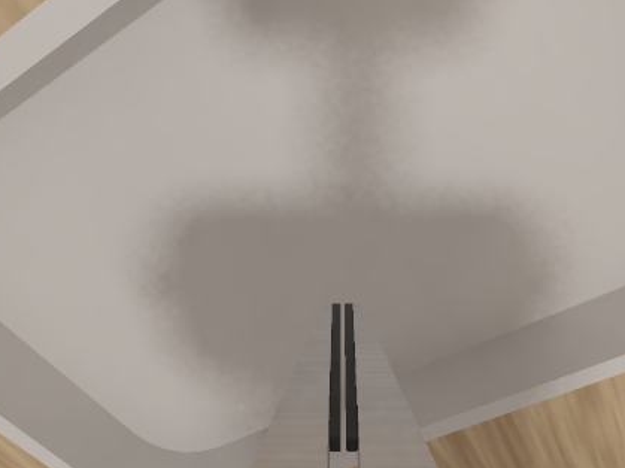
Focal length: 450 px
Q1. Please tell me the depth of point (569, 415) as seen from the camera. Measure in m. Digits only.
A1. 0.181

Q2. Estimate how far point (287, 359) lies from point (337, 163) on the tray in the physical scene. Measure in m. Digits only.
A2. 0.081

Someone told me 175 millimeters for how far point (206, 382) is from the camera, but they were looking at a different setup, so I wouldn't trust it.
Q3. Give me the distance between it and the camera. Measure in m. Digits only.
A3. 0.179

